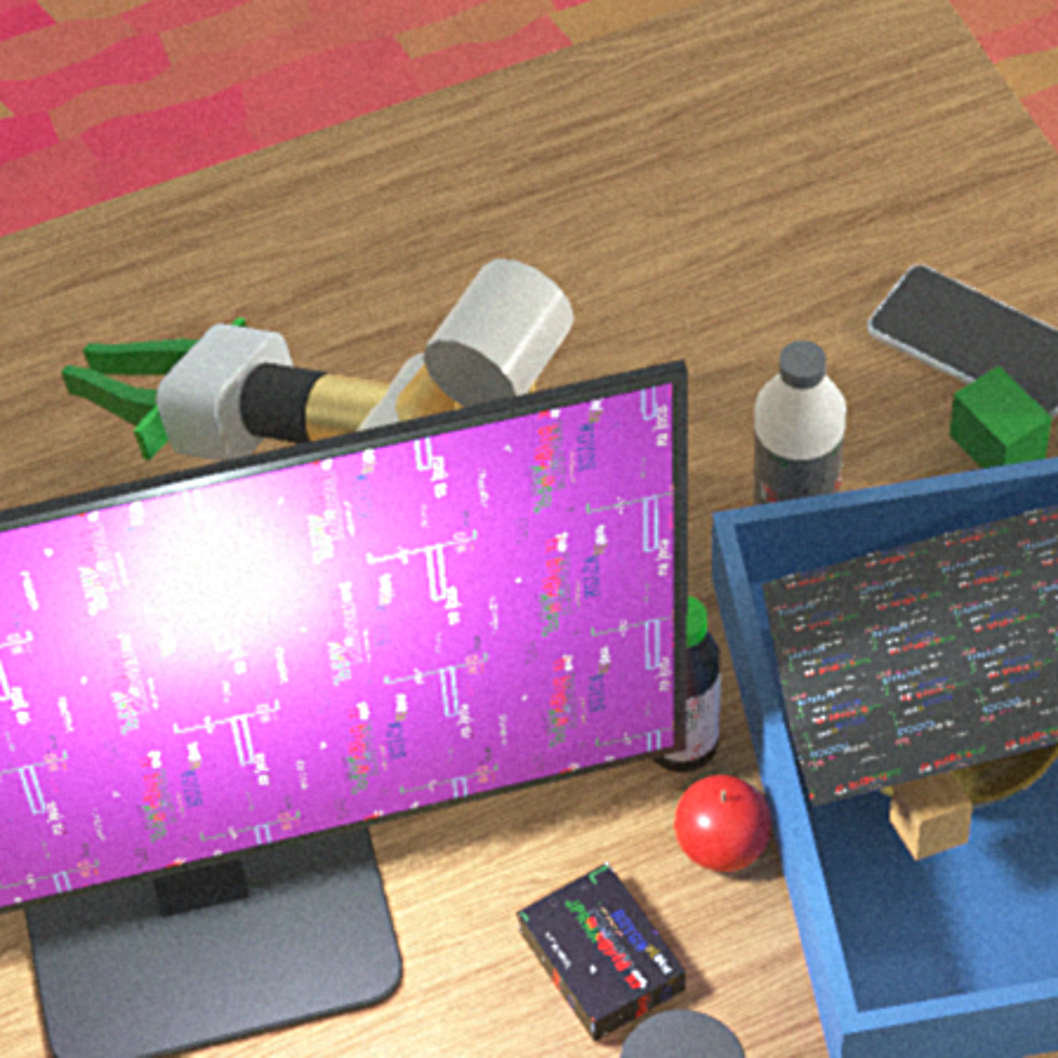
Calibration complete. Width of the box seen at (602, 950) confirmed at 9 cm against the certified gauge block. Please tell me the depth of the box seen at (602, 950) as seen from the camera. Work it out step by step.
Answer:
Physical span = 9.0 cm, as given
Edges: (553, 983), (647, 919)
Apparent span = √((647 - 553)² + (983 - 919)²) = 114 px
Focal length ≈ 3220 px
Depth = focal length × physical span / apparent span = 3220 × 9.0 / 114 = 254.2 cm
